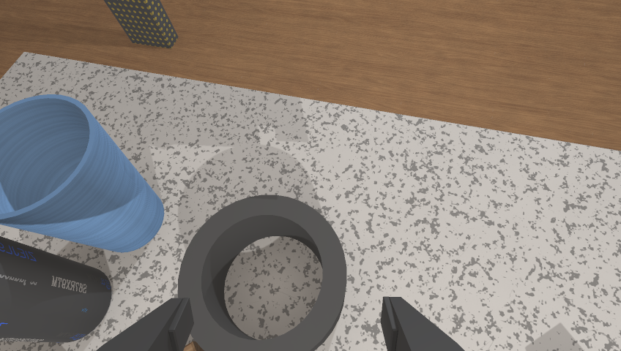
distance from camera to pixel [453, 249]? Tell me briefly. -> Roughly 257 millimetres.
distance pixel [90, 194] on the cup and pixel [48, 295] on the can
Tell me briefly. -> Somewhere around 66 millimetres.
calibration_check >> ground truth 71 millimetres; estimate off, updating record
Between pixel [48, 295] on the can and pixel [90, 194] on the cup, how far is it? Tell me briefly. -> It comes to 71 millimetres.
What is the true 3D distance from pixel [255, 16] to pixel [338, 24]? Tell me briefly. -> 411 millimetres
